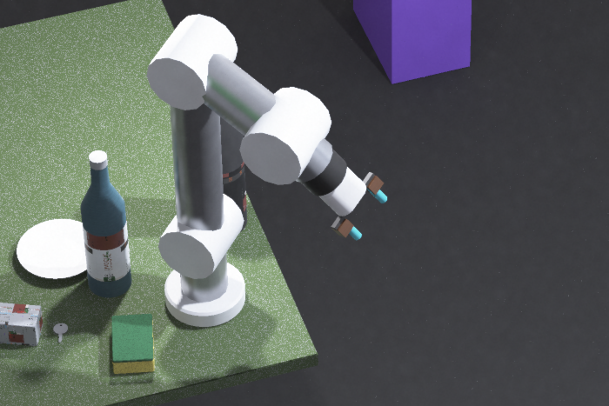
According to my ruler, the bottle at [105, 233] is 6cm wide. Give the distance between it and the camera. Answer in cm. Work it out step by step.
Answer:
True size ≈ 6.0 cm (your figure)
Edge pixels: (83, 226), (125, 222)
Apparent size = √((125 - 83)² + (226 - 222)²) = 42 px
Focal length ≈ 2820 px
Depth = focal length × true size / apparent size = 2820 × 6.0 / 42 = 402.9 cm
